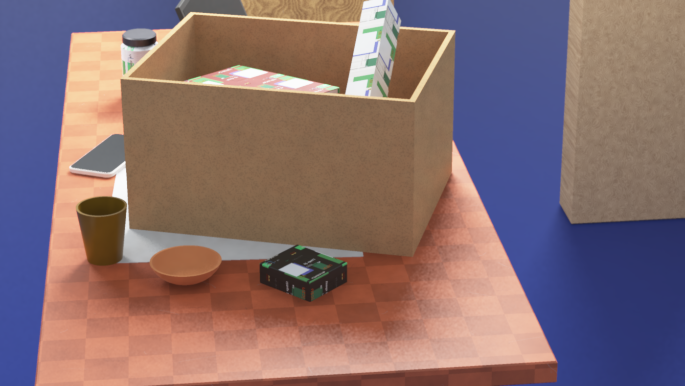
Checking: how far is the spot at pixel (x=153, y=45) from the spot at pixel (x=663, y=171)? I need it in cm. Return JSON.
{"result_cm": 174}
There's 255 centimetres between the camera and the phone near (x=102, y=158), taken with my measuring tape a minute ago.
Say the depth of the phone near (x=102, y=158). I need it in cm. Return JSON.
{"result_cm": 255}
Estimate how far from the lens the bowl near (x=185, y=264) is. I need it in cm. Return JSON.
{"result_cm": 222}
